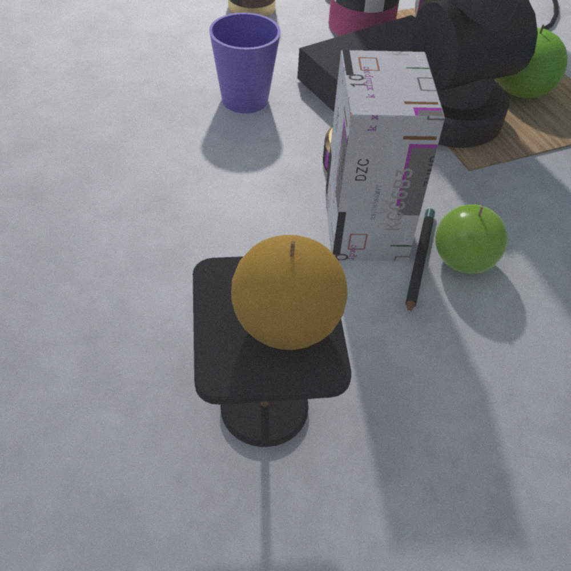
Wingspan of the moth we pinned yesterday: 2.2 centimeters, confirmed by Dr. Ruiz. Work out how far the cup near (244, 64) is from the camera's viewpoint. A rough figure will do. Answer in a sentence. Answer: The distance from the camera to the cup near (244, 64) is 73 centimeters.
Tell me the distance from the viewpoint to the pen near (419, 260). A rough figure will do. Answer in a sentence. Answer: The distance from the camera to the pen near (419, 260) is 63 centimeters.
